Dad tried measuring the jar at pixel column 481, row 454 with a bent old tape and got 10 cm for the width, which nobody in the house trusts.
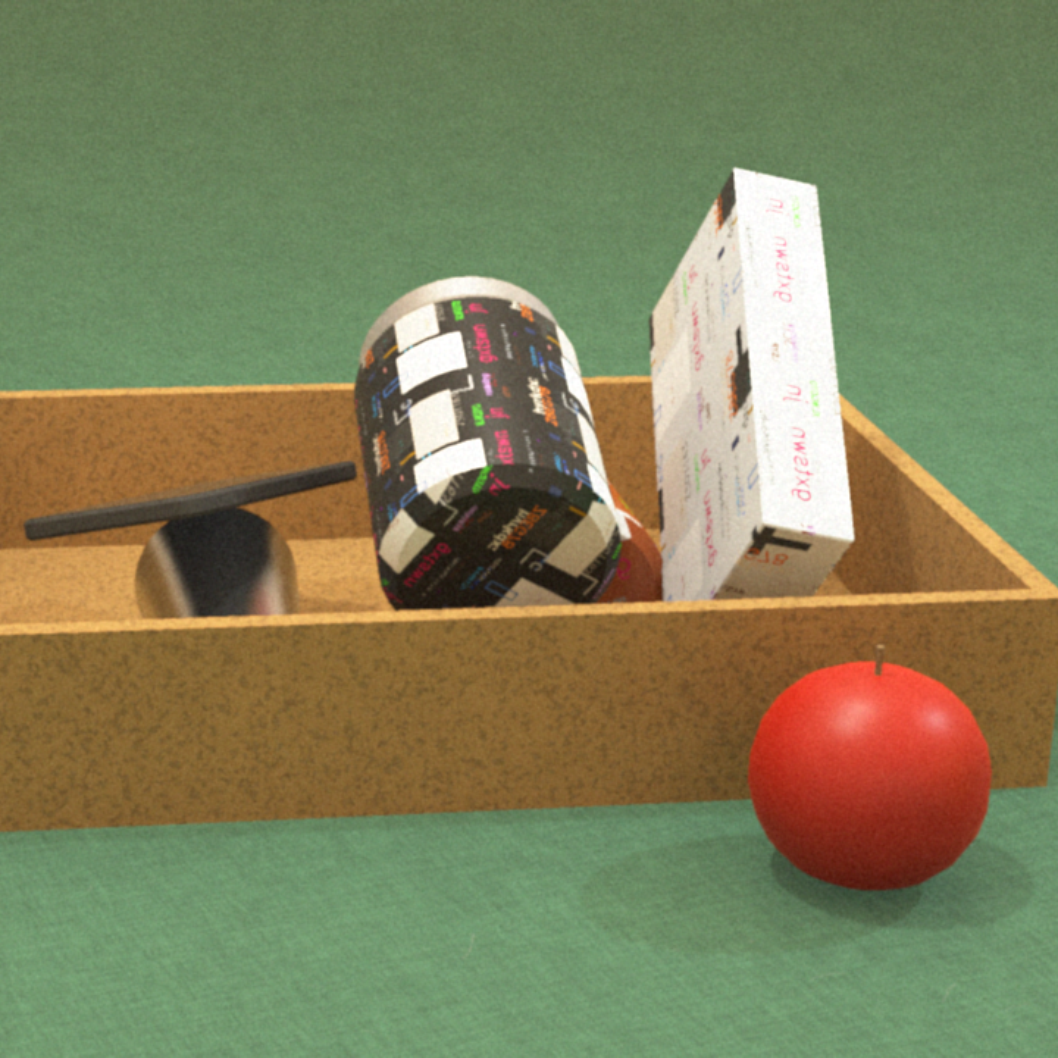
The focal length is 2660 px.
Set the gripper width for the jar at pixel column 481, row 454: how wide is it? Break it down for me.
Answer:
Depth ≈ 98.6 cm
Edges: (364, 463), (594, 430)
Size in the image = √((594 - 364)² + (463 - 430)²) = 232 px
True size = depth × size in the image / focal length = 98.6 × 232 / 2660 = 8.6 cm
